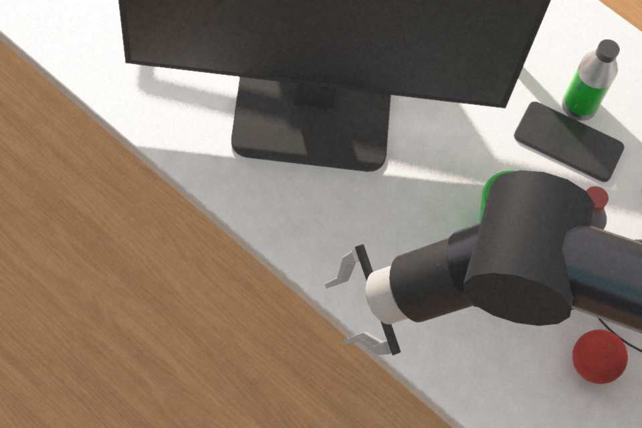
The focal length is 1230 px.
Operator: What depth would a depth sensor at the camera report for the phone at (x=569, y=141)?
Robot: The depth is 177.2 centimetres.
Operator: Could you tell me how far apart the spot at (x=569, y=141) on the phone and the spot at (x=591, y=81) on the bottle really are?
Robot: The distance is about 10.4 centimetres.
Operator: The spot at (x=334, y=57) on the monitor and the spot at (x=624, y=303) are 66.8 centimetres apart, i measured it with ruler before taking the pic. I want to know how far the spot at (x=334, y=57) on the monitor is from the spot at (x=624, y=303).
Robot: 66.8 centimetres
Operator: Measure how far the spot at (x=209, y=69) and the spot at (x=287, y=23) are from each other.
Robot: I get 17.6 centimetres.
